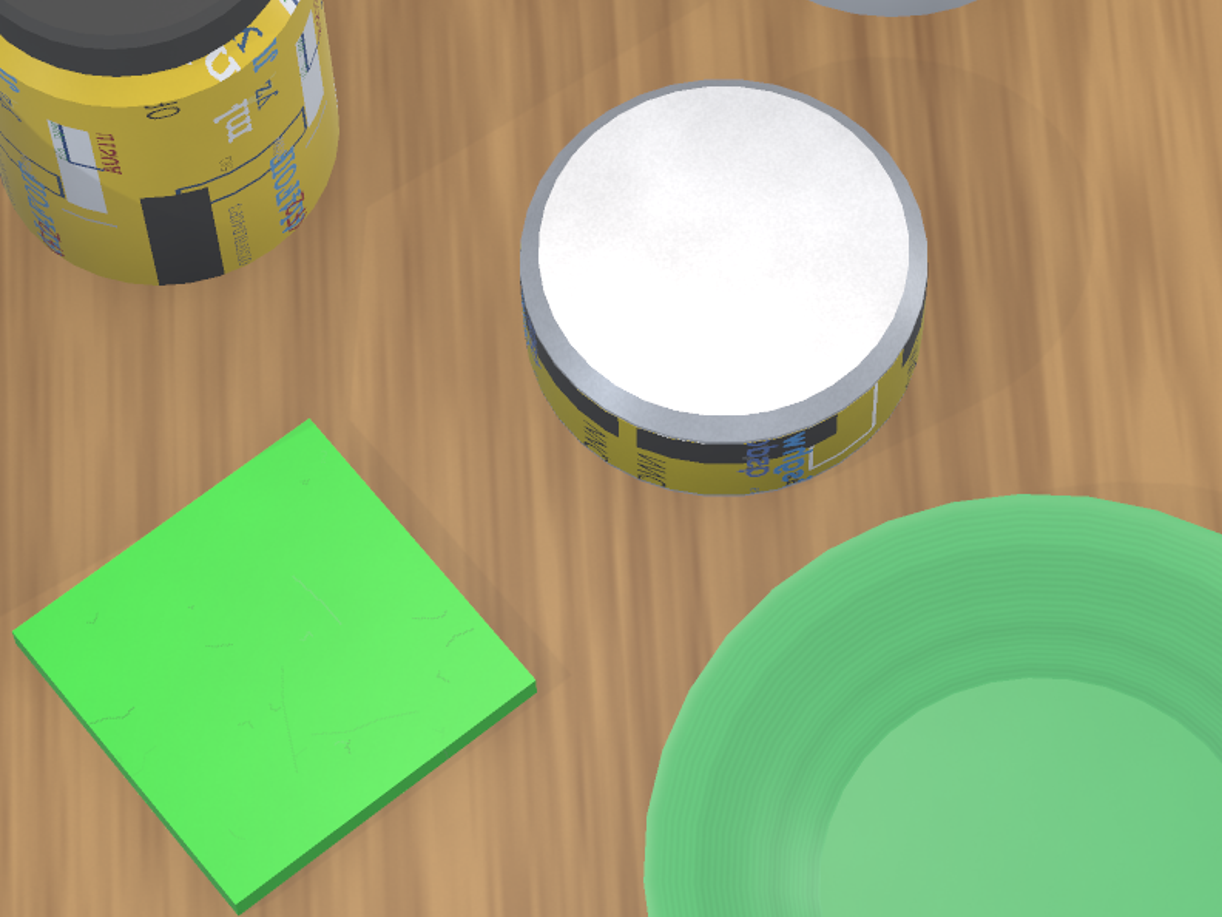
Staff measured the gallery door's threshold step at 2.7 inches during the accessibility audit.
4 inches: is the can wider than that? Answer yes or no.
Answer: No
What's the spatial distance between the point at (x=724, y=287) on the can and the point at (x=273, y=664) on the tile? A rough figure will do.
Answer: 5 inches
